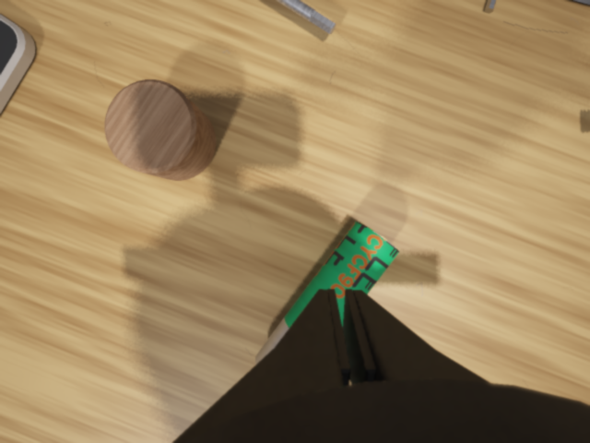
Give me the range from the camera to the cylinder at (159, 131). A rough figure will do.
4 in.
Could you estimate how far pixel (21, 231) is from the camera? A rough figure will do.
6 in.
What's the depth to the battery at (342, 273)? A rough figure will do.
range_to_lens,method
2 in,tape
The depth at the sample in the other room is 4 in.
2 in.
